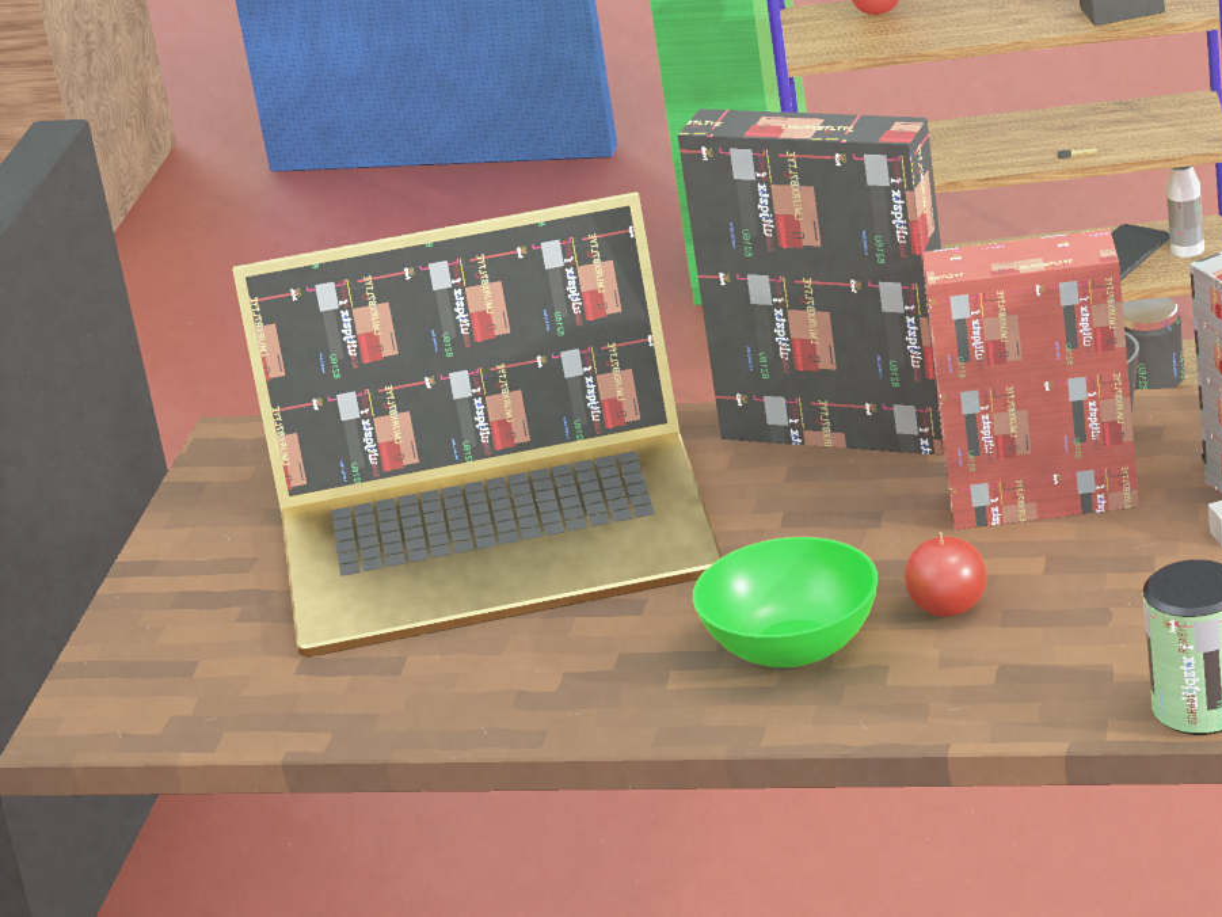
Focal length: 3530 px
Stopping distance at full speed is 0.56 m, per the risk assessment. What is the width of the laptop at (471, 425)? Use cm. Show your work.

Distance ≈ 302.3 cm
Edges: (271, 462), (671, 387)
Size in the image = sqrt((671 - 271)^2 + (462 - 387)^2) = 407 px
Real size = distance * size in the image / focal length = 302.3 * 407 / 3530 = 34.9 cm
